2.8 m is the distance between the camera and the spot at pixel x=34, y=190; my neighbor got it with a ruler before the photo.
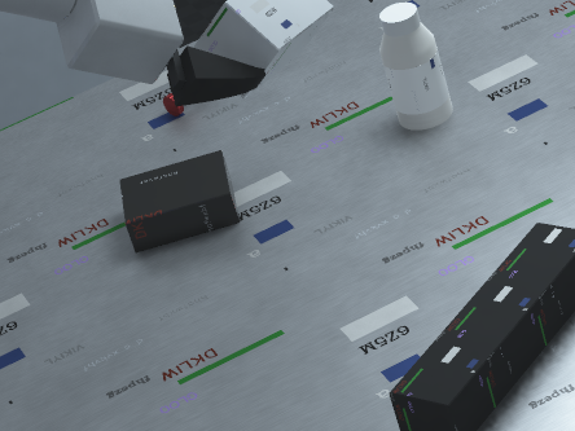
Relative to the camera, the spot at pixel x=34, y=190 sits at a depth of 2.8 m.
